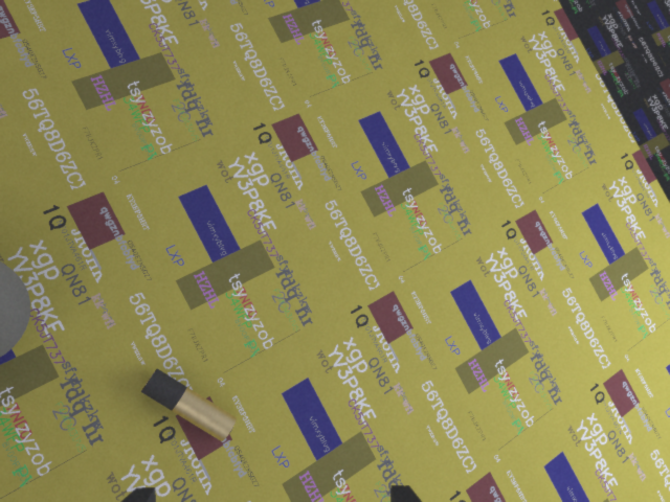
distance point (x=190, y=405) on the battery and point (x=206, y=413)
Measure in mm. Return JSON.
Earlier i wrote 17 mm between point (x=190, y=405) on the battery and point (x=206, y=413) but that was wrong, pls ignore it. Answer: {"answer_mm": 13}
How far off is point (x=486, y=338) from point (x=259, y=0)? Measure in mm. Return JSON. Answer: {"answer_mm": 342}
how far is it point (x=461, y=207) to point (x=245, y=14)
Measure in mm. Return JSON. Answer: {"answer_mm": 244}
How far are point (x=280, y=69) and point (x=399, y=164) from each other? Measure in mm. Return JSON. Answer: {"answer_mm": 127}
